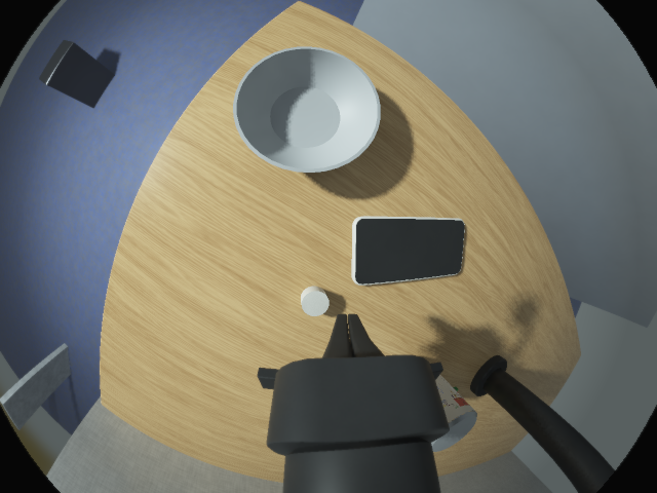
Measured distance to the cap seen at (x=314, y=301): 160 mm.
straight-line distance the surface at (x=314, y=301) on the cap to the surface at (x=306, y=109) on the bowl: 141 mm
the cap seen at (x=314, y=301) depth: 160 mm
